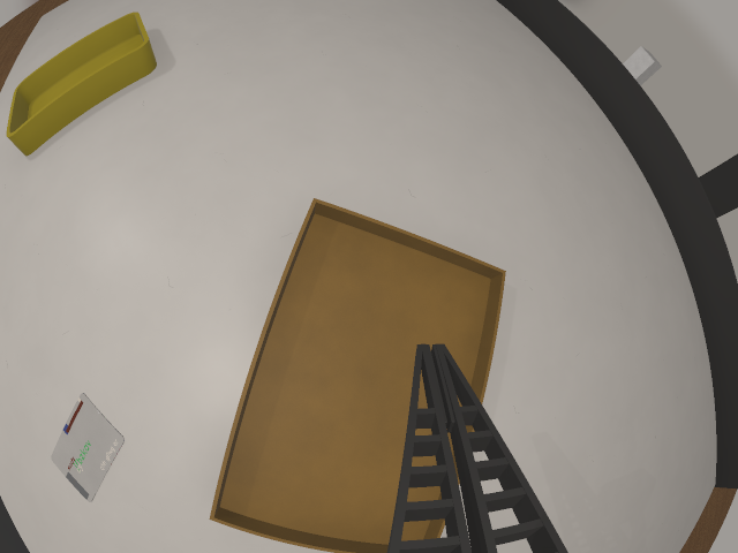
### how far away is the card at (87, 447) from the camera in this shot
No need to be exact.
Its depth is about 15cm.

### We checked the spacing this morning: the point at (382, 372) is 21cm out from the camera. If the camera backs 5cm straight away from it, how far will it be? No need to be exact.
It works out to 26cm.

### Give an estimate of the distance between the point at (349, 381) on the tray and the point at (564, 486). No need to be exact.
I get 25cm.

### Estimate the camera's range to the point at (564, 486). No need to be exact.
Depth: 21cm.

